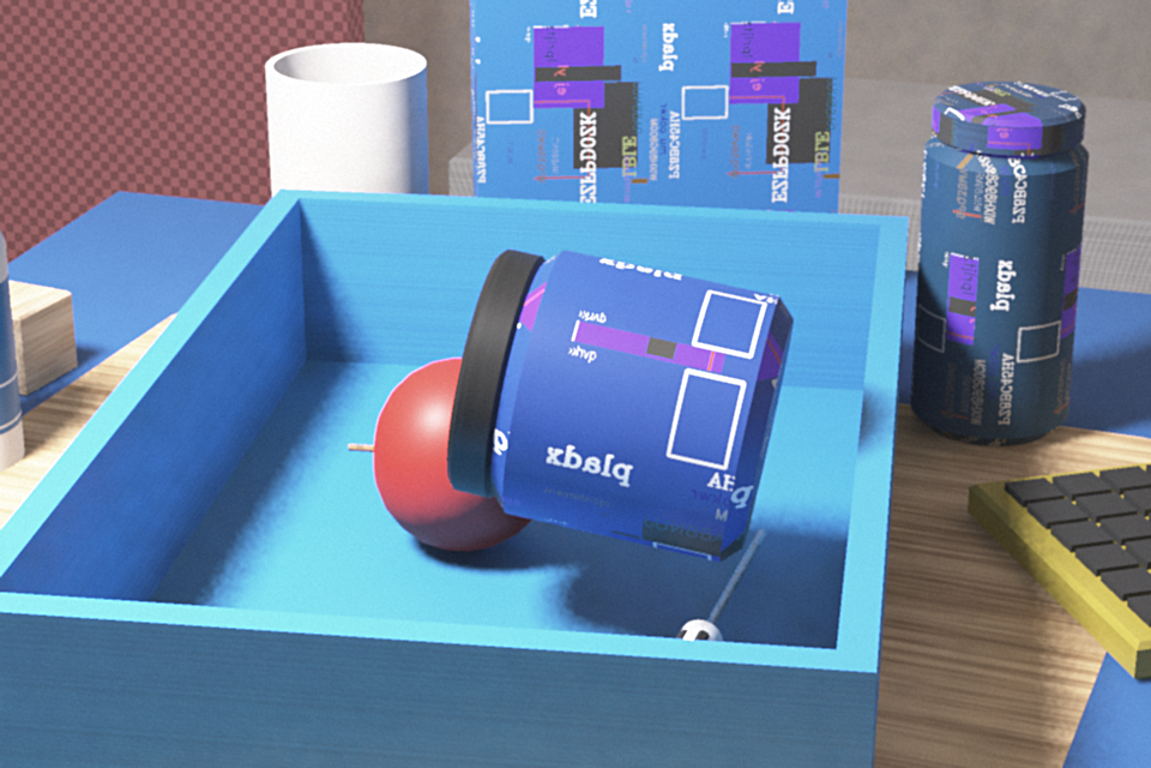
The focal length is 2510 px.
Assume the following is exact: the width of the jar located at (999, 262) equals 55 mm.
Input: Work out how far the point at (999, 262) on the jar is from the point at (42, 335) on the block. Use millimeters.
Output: 351 mm
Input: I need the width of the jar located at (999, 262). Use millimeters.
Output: 55 mm
